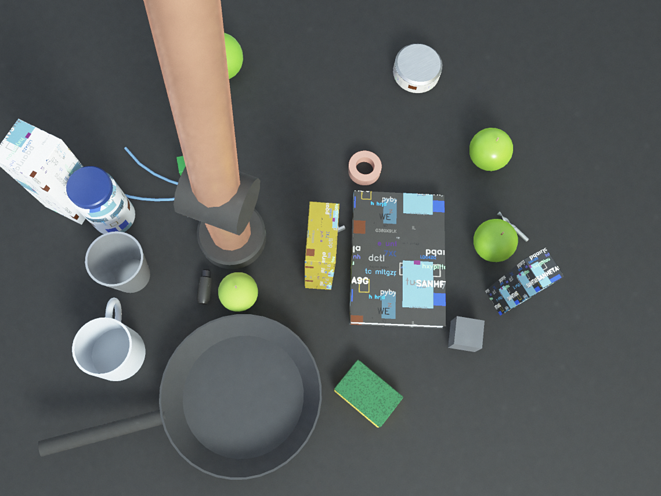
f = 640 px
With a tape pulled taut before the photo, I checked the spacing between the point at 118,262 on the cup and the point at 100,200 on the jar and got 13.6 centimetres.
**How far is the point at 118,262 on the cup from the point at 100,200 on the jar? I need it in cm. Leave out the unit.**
13.6

